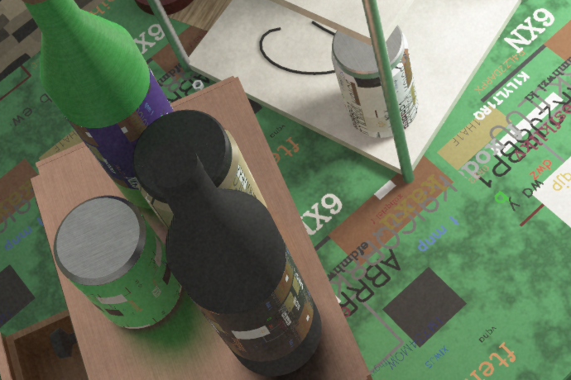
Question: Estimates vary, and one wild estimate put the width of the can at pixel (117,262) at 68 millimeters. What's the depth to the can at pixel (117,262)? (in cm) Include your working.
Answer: Physical size ≈ 7.2 cm
Edge pixels: (85, 296), (152, 228)
Size in the image = sqrt((152 - 85)^2 + (296 - 228)^2) = 95 px
Focal length ≈ 1100 px
Distance from the camera = focal length * physical size / size in the image = 1100 * 7.2 / 95 = 83.4 cm
